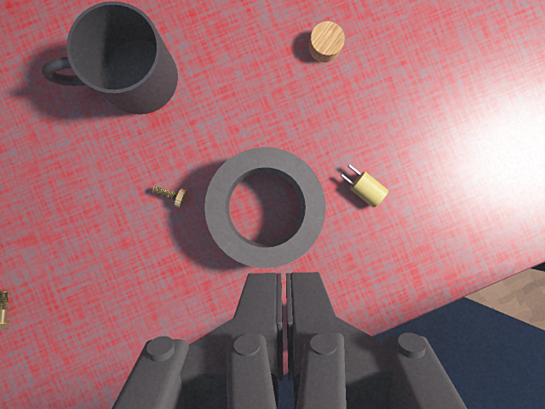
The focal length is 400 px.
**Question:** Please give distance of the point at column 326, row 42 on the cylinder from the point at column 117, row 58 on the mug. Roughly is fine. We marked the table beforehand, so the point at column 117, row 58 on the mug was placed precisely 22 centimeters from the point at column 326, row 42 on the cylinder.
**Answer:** 22 centimeters

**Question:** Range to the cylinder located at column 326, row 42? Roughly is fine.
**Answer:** about 42 centimeters

